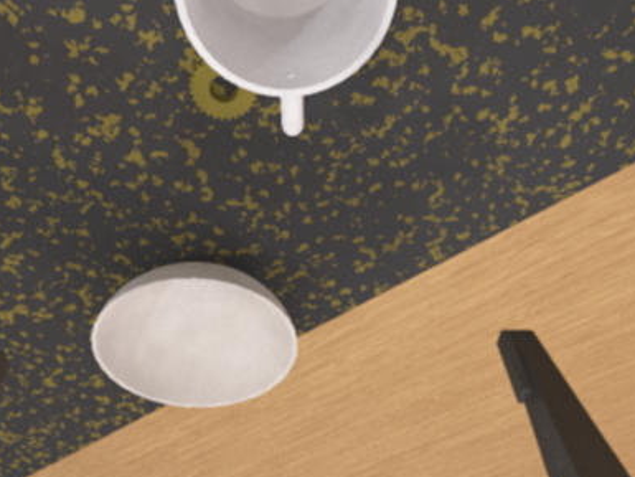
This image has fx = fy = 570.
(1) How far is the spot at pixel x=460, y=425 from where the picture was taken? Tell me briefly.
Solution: Somewhere near 228 cm.
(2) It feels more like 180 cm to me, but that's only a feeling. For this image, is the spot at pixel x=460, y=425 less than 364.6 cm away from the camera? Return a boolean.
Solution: True
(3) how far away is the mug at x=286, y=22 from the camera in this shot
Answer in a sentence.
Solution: The camera is 30.3 cm from the mug at x=286, y=22.
